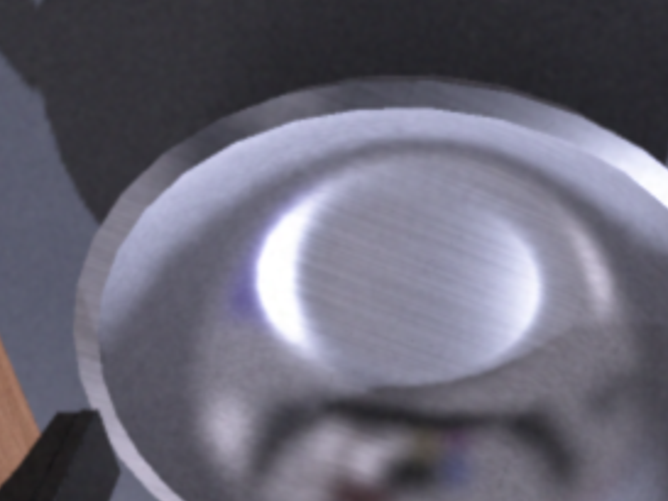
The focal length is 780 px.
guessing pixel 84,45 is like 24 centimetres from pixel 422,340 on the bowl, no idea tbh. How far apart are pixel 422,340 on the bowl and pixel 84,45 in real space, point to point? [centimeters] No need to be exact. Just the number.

7

